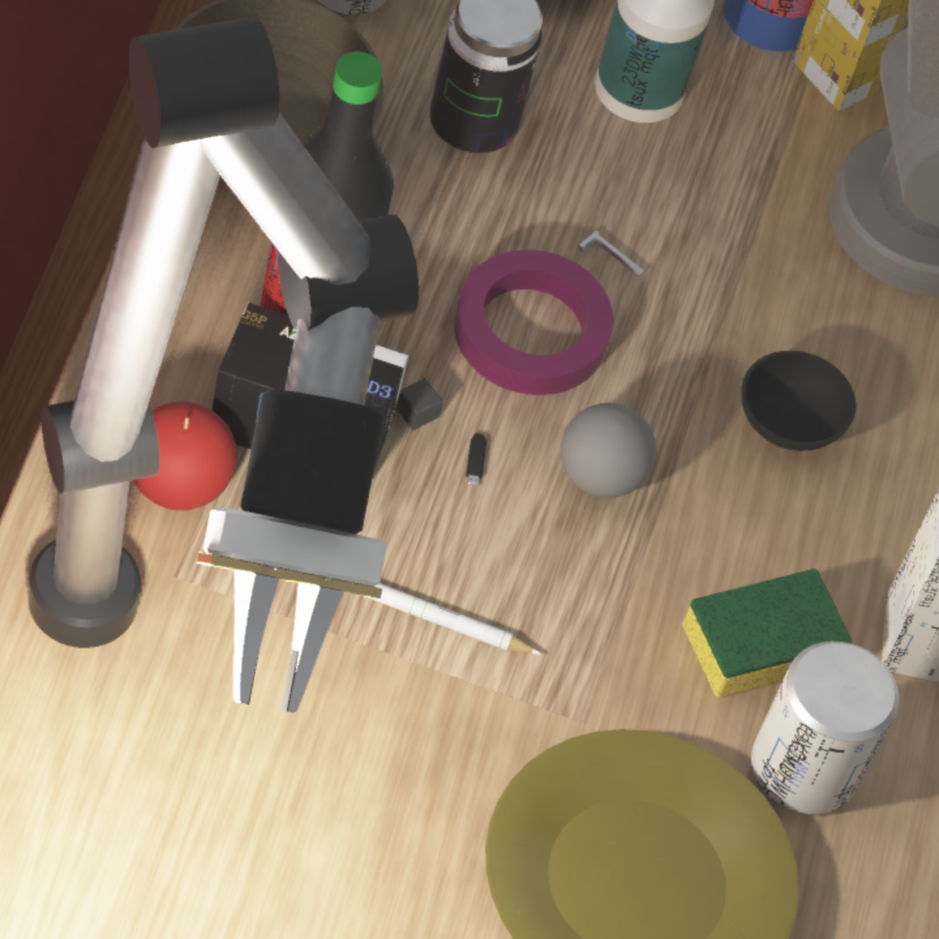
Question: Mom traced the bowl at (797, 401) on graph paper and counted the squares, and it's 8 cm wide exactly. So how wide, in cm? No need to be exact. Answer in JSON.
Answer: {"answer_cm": 8}

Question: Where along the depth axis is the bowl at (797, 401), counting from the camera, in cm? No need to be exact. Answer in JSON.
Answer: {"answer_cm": 242}

